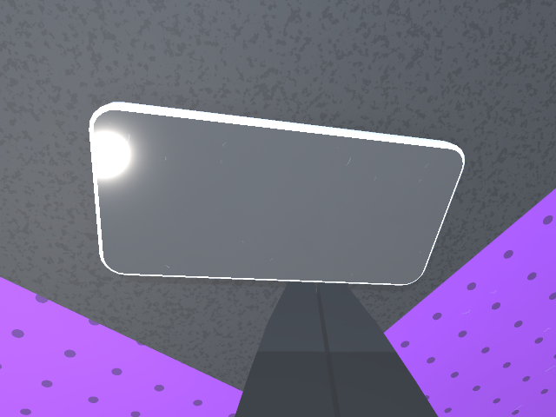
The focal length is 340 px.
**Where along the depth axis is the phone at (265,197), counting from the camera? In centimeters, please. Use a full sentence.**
The phone at (265,197) has a depth from the camera of 14.9 cm.

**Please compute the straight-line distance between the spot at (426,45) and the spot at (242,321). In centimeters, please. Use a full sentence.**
The straight-line distance between the spot at (426,45) and the spot at (242,321) is 15.8 cm.

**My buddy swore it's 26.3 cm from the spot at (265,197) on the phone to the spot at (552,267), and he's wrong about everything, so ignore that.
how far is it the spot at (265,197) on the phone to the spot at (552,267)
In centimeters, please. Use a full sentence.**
From the spot at (265,197) on the phone to the spot at (552,267) it is 18.2 cm.

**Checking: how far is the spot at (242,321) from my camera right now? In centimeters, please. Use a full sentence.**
The range from the camera to the spot at (242,321) is 18.8 cm.

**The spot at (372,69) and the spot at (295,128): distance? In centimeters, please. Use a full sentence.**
Going straight from the spot at (372,69) to the spot at (295,128) covers 4 cm.

